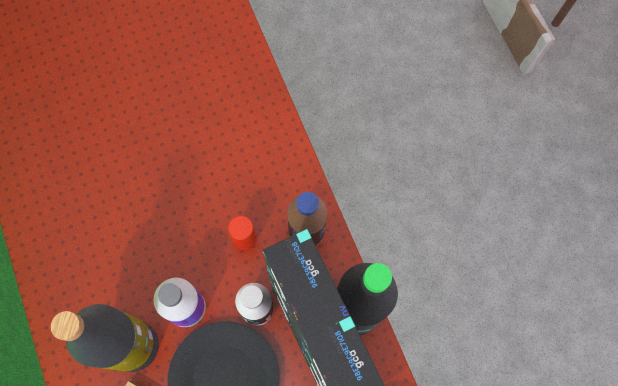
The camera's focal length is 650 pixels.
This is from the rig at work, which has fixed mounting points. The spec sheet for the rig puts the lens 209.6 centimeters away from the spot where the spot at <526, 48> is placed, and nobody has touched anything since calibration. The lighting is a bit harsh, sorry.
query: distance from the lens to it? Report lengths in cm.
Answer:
You said it's 209.6 centimeters.
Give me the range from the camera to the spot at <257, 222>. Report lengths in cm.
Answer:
104.1 centimeters.
